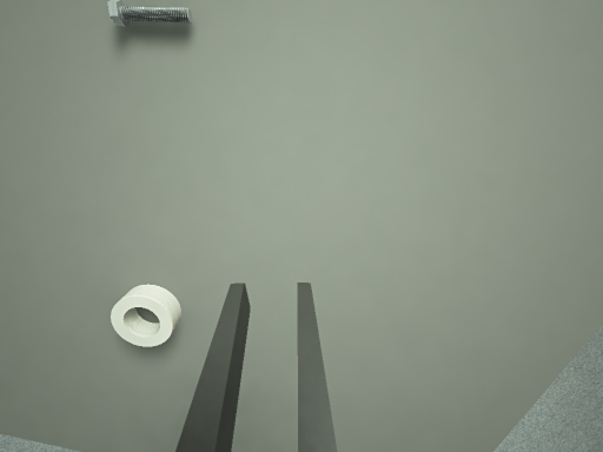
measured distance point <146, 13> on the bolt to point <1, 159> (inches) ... 6.4
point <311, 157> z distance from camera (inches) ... 8.5
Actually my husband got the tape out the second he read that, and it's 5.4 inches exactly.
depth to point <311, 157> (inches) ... 5.4
